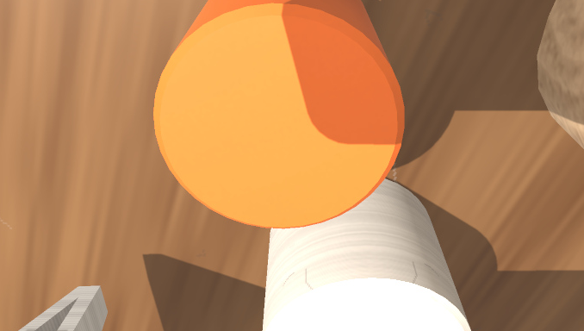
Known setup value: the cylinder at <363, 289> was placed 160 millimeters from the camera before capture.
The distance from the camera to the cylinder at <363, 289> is 160 millimeters.
